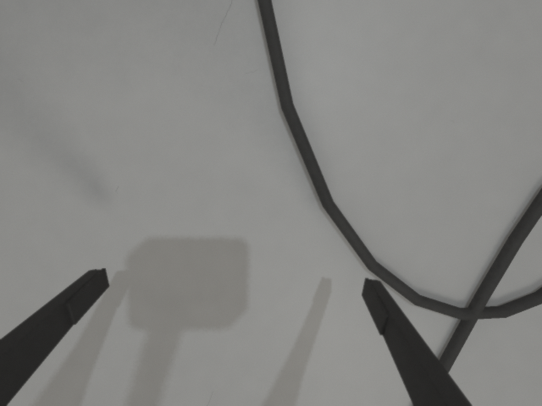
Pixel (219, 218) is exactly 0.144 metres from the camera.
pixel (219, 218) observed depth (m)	0.144
